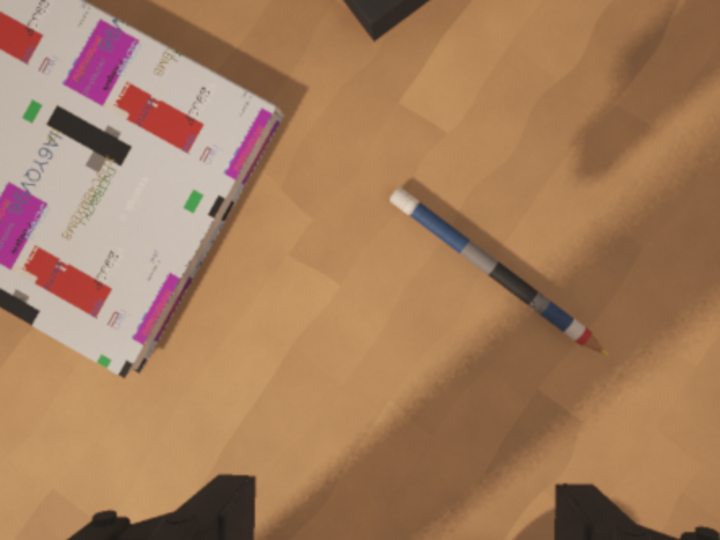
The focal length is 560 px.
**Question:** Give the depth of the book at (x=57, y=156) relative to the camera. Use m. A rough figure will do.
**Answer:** 0.28m.

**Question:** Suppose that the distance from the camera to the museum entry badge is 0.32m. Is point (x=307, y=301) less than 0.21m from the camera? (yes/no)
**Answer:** No.

